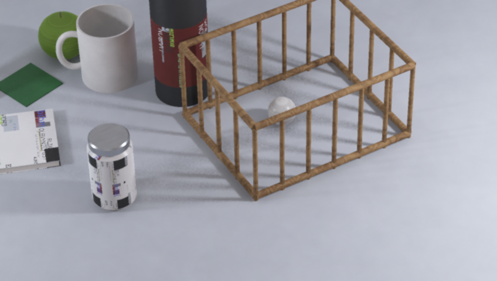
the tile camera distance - 8.4ft.
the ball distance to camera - 8.1ft.
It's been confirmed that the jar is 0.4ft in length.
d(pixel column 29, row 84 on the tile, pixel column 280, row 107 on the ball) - 1.3ft.
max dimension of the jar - 0.4ft.
